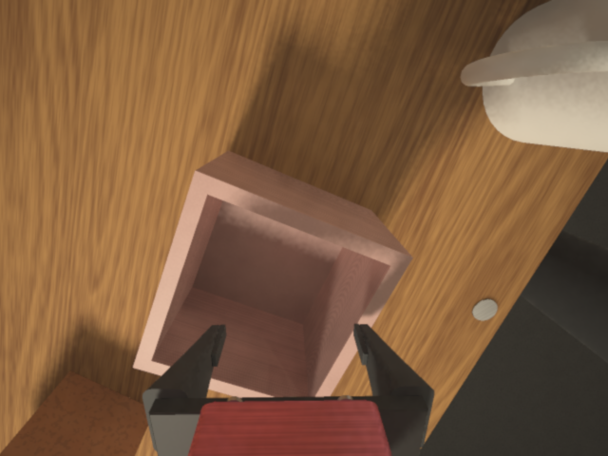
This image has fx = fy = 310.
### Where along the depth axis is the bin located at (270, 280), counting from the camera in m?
0.231m

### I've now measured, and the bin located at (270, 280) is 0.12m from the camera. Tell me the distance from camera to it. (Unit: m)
0.12m

